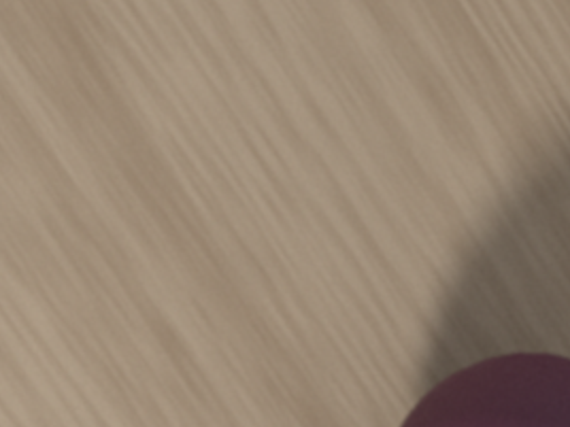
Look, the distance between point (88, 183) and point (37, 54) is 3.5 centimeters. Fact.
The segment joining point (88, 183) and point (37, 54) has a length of 3.5 centimeters.
